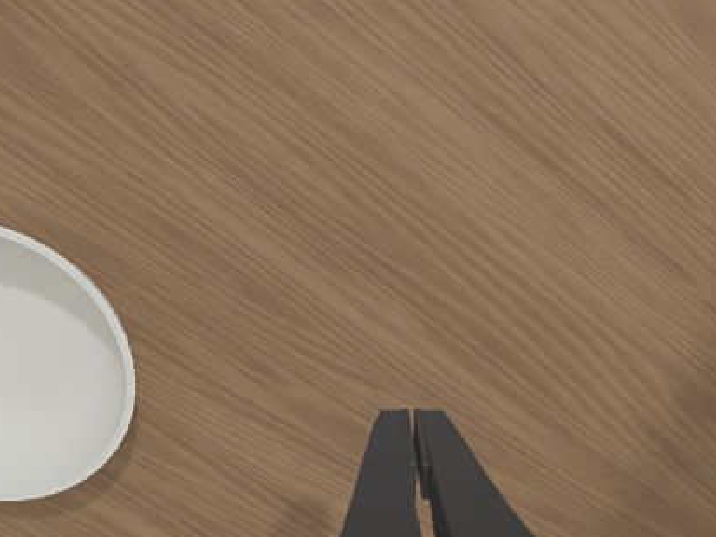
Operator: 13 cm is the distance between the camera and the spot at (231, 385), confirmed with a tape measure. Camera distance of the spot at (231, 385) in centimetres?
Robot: 13 centimeters.
